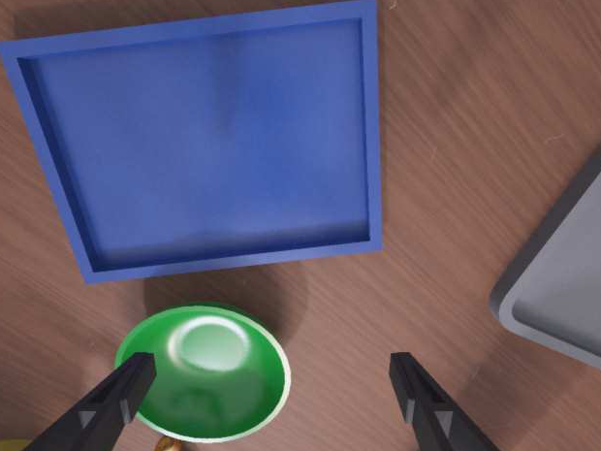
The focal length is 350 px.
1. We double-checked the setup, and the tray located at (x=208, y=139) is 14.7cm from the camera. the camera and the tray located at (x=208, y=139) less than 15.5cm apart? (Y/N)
Y
